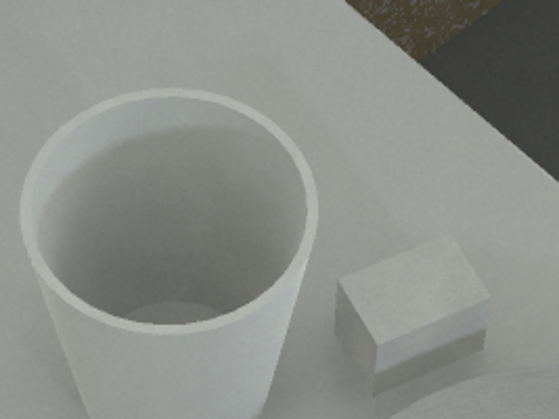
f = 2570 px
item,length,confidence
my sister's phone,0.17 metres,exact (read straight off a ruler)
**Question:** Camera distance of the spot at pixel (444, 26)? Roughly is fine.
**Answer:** 2 metres.

